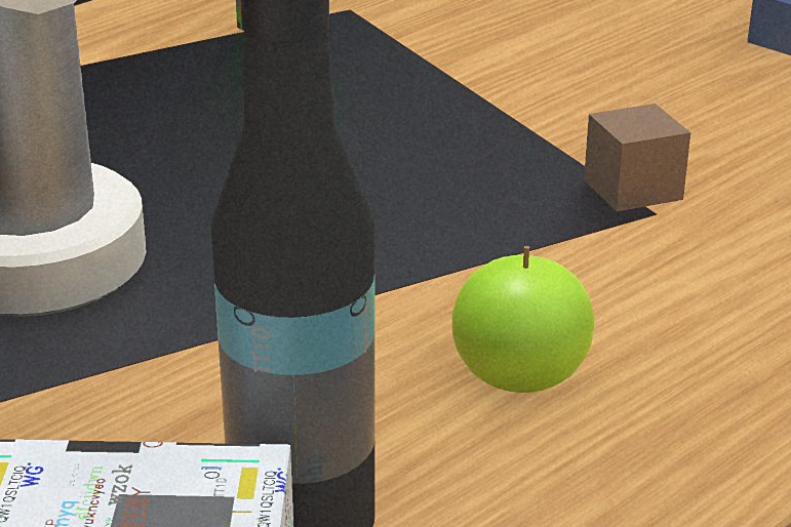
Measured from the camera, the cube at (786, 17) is 1.04 meters away.
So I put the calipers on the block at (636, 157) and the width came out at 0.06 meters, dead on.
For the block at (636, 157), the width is 0.06 meters.
